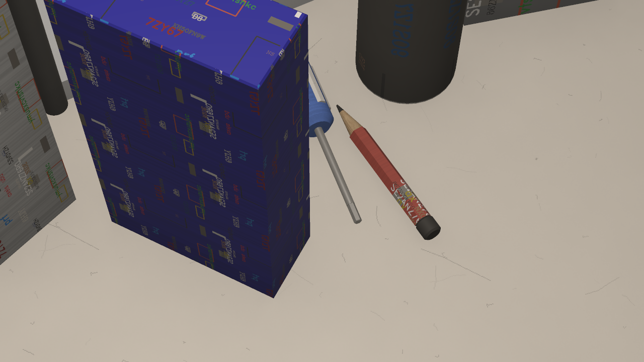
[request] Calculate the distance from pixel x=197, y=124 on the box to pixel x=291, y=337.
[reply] 139 mm
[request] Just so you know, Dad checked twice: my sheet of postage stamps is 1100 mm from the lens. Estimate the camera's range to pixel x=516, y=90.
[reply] 631 mm
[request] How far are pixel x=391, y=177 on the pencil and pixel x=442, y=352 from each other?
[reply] 92 mm
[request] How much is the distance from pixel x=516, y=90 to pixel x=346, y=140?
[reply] 95 mm
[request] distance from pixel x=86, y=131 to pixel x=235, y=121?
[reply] 100 mm
